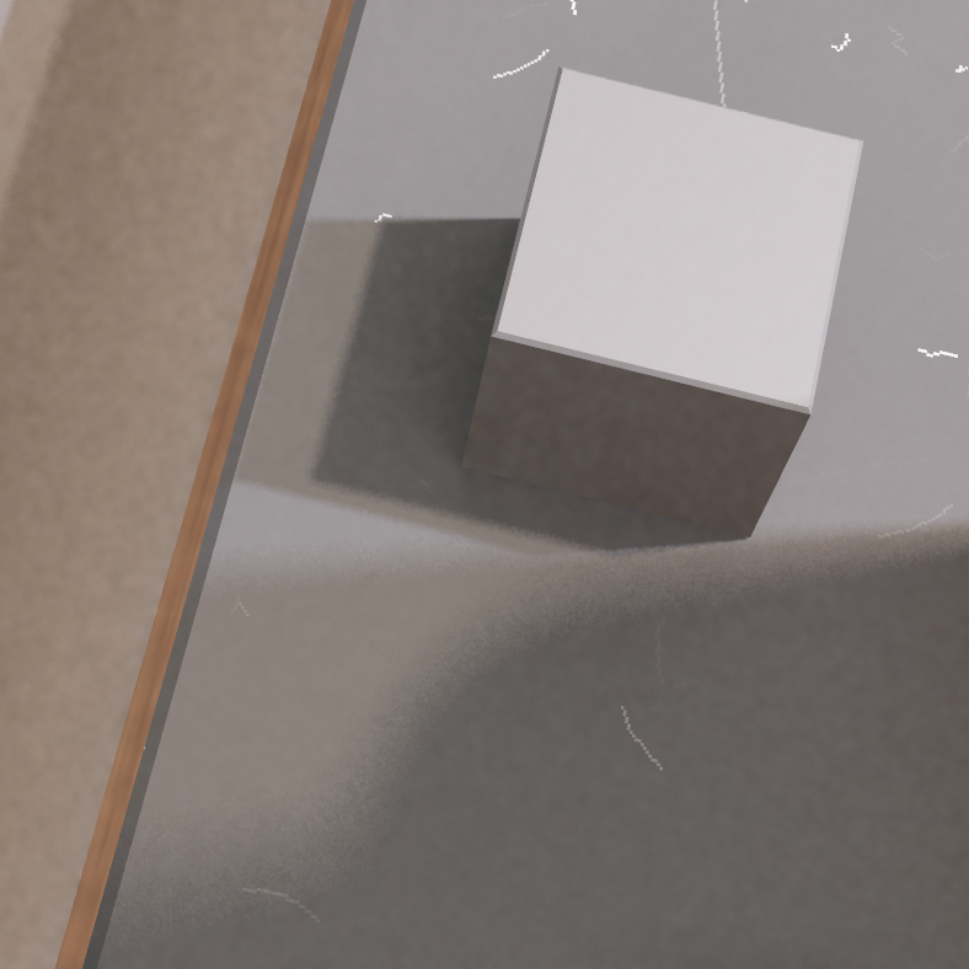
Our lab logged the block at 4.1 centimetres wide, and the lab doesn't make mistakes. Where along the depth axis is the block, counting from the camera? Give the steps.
Real size = 4.1 cm (from the question)
Edge pixels: (509, 266), (825, 343)
Size in pixels = sqrt((825 - 509)^2 + (343 - 266)^2) = 325 px
Focal length ≈ 2730 px
Distance = focal length * real size / size in pixels = 2730 * 4.1 / 325 = 34.4 cm
